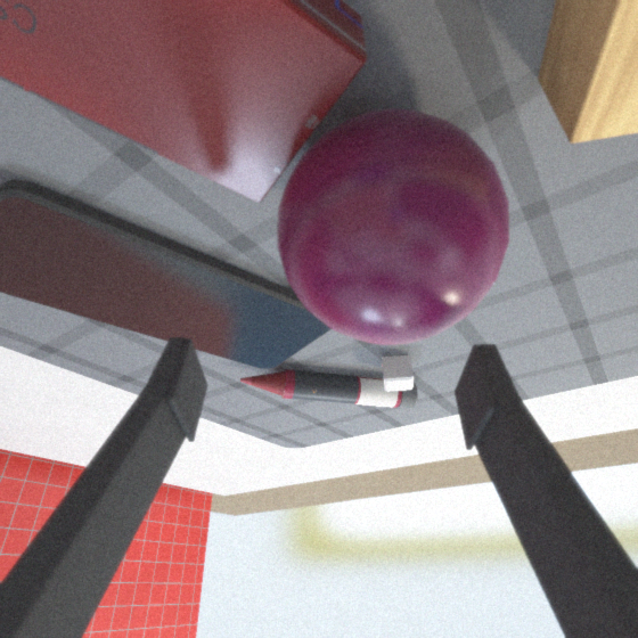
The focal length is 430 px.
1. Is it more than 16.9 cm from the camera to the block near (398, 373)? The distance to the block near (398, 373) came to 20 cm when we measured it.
yes
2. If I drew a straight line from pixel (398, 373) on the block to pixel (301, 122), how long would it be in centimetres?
Straight line: 13.8 cm.
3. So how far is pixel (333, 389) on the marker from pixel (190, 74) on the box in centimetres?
It comes to 16 cm.
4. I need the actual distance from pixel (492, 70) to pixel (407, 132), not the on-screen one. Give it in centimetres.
3.4 cm
